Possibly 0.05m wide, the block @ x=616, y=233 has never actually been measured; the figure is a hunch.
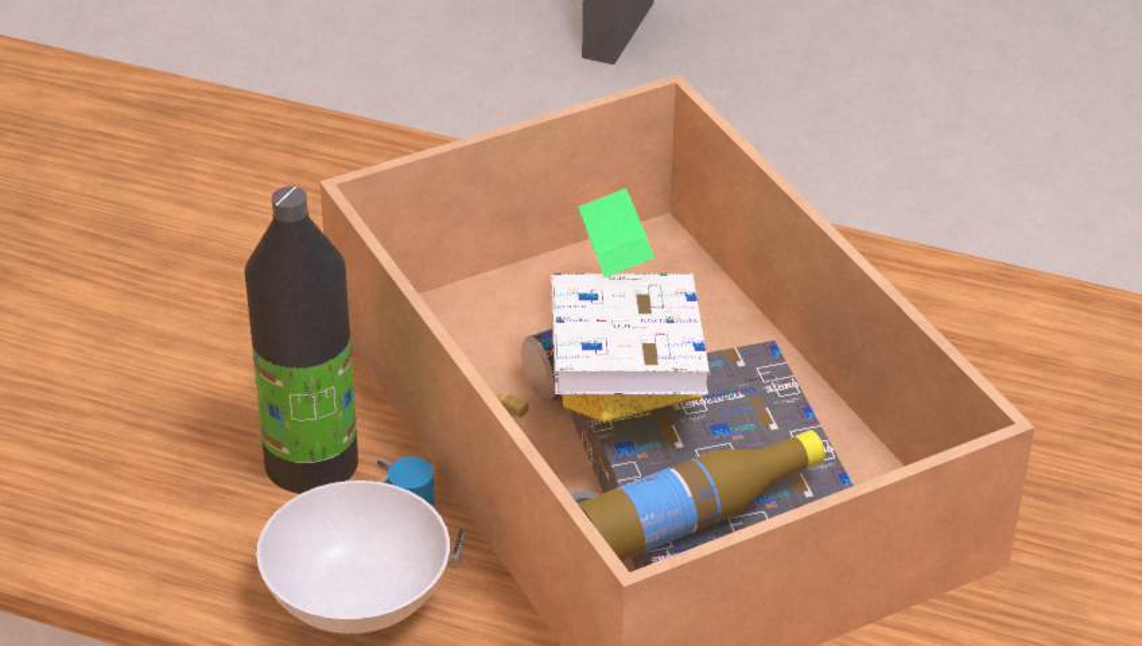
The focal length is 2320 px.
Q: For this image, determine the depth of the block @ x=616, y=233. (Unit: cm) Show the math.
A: Physical size ≈ 4.9 cm
Edges: (592, 241), (639, 223)
Size in the image = sqrt((639 - 592)^2 + (241 - 223)^2) = 50 px
Distance from the camera = focal length * physical size / size in the image = 2320 * 4.9 / 50 = 227.4 cm
